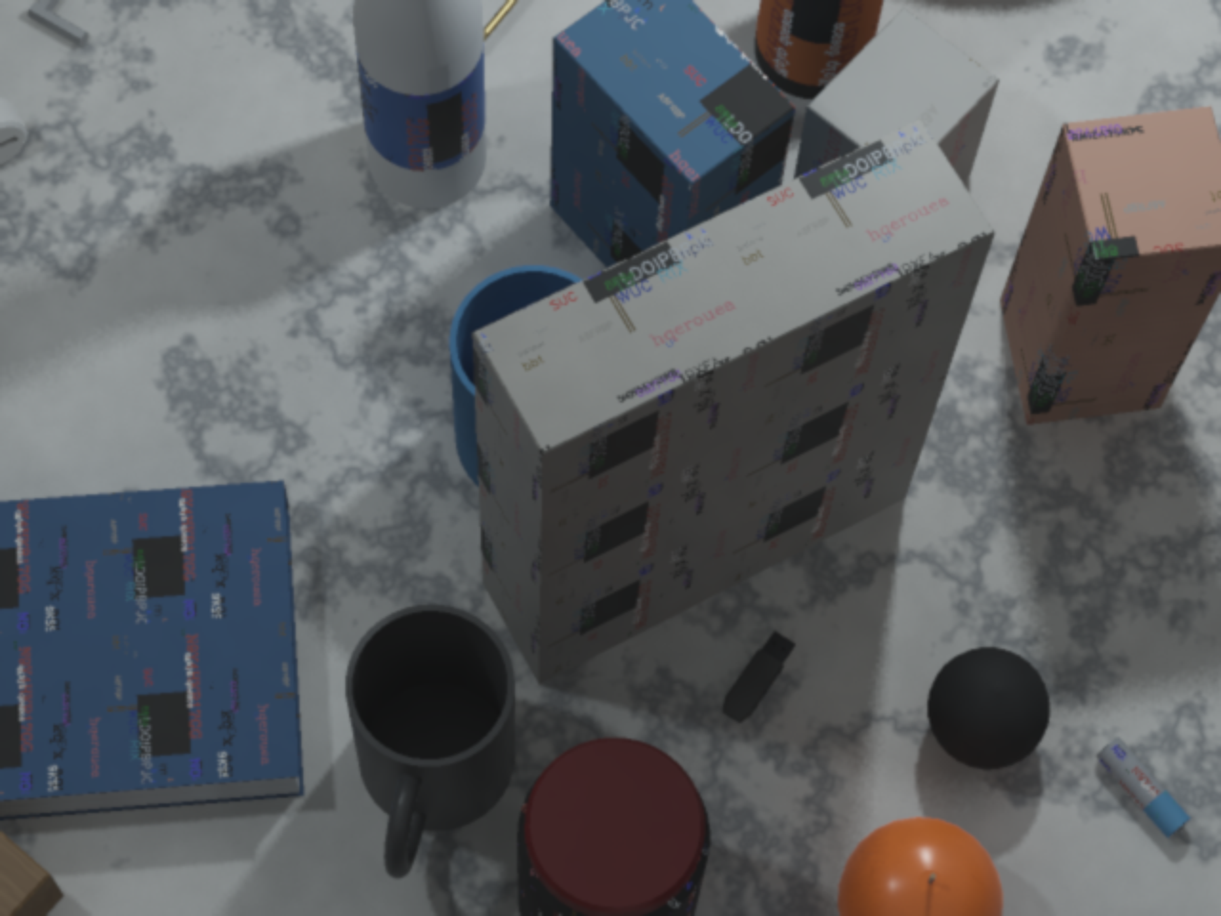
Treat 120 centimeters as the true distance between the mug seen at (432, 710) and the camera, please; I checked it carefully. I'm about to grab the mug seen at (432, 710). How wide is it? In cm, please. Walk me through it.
Depth ≈ 120.0 cm, as given
Endpoints: (358, 751), (513, 720)
Apparent size = sqrt((513 - 358)^2 + (751 - 720)^2) = 158 px
Focal length ≈ 2870 px
Physical size = depth * apparent size / focal length = 120.0 * 158 / 2870 = 6.6 cm
